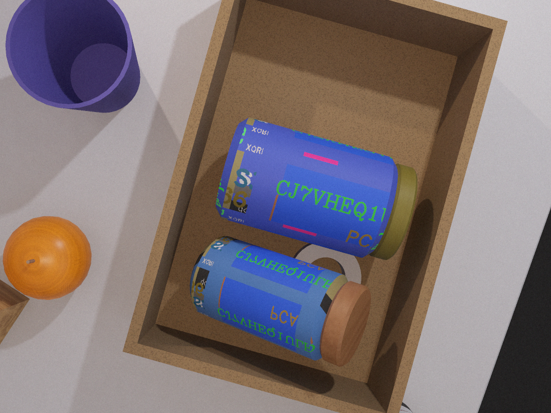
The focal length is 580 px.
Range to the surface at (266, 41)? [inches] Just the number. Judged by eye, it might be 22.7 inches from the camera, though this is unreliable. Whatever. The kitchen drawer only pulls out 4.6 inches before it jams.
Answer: 19
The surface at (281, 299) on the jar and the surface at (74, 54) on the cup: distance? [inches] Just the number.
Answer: 10.5
